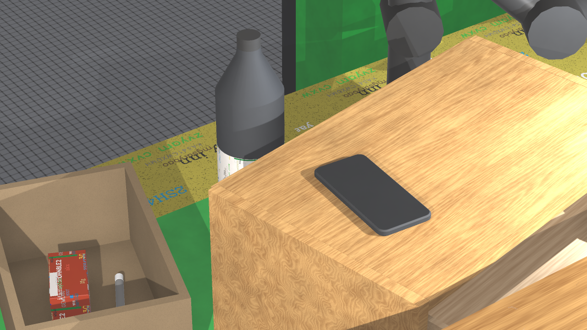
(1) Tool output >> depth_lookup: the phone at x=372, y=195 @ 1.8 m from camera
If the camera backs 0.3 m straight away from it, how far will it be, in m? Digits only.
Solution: 2.1
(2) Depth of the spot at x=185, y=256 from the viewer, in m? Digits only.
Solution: 2.18
